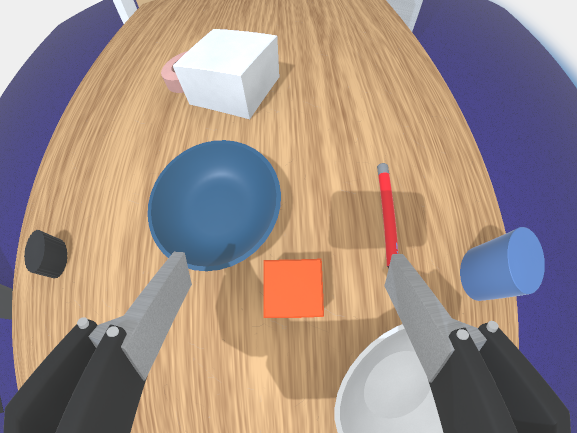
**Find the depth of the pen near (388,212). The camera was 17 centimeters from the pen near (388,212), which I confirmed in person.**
17 centimeters

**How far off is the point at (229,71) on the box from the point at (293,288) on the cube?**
about 15.9 centimeters

